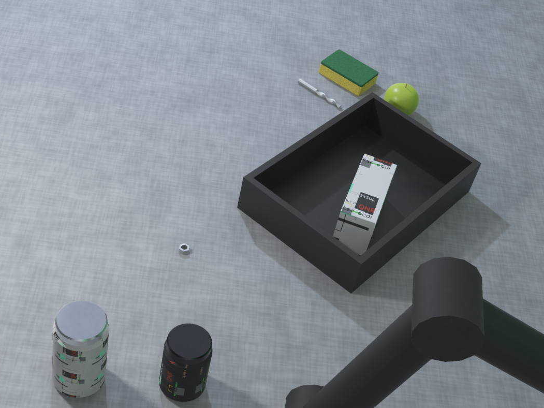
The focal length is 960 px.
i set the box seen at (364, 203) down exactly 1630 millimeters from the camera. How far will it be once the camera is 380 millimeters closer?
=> 1250 millimeters
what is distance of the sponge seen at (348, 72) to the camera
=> approx. 1985 millimeters
